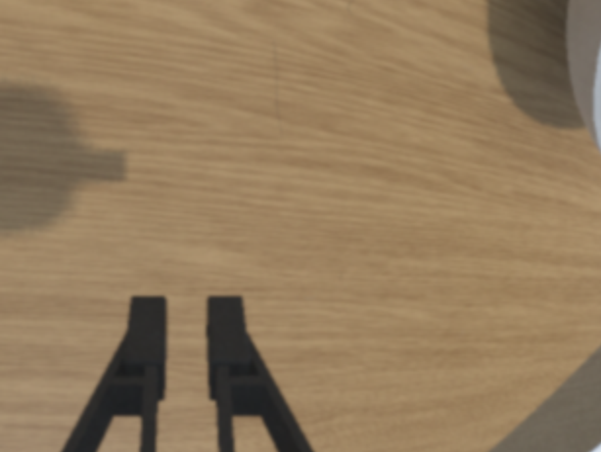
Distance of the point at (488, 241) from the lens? 0.27 meters.
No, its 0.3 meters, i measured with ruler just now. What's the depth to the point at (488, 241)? 0.3 meters.
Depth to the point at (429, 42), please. 0.21 meters.
